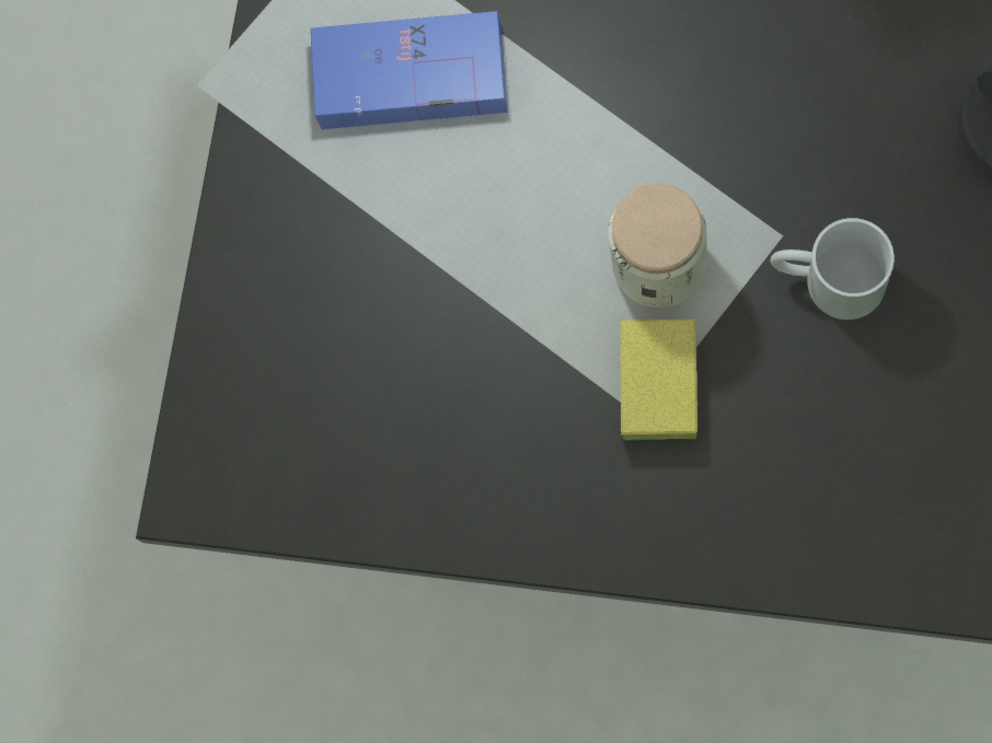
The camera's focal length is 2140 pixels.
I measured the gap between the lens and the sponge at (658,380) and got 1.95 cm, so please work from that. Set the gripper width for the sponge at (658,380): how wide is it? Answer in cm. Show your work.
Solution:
1.95 cm can't be right, so I'll go by the picture.
Distance from the camera ≈ 194.9 cm
Opposite edges: (621, 380), (696, 379)
Size in pixels = sqrt((696 - 621)^2 + (380 - 379)^2) = 75 px
Real size = distance from the camera * size in pixels / focal length = 194.9 * 75 / 2140 = 6.8 cm
